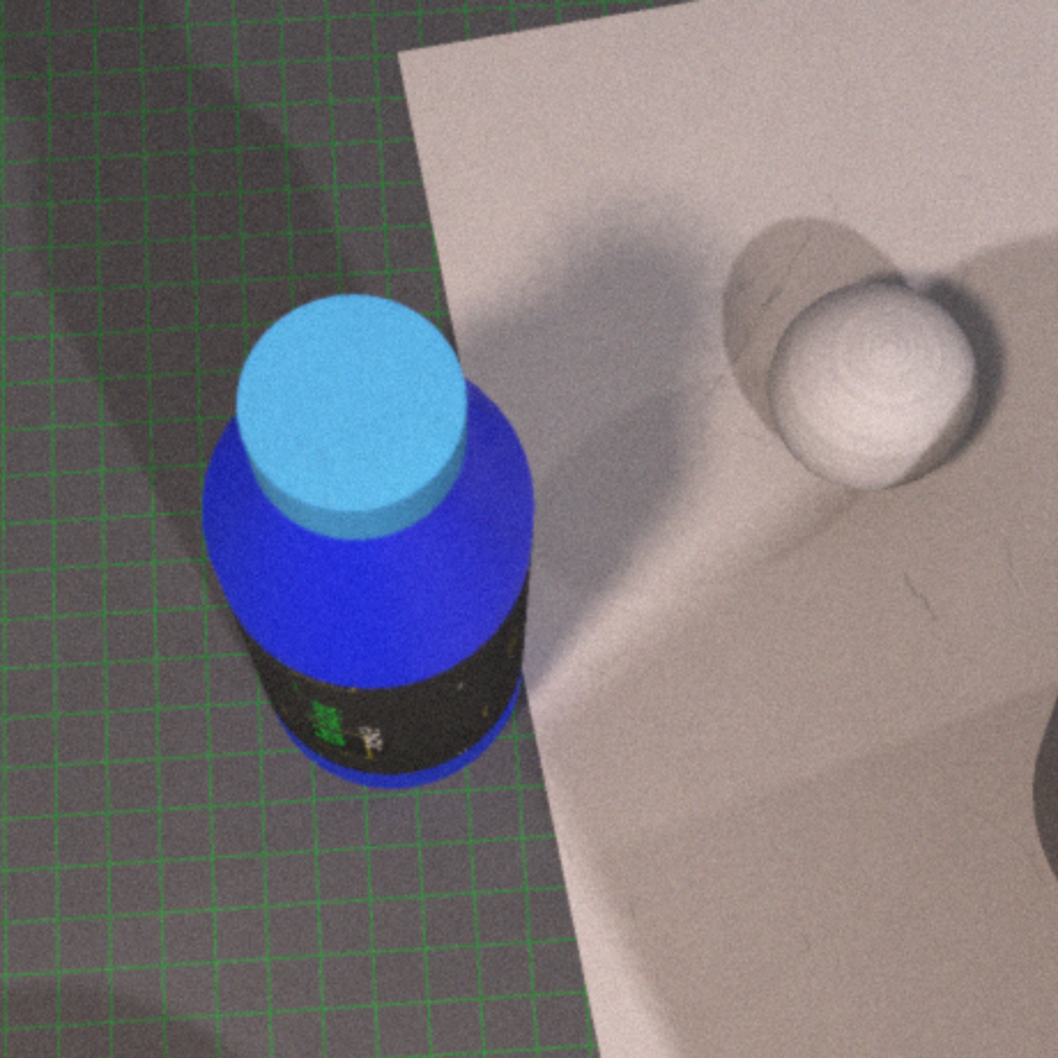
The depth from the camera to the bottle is 30.3 cm.
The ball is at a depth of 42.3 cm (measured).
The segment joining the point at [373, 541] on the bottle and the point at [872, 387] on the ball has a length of 14.3 cm.
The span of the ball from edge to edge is 4 cm.
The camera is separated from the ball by 42.3 cm.
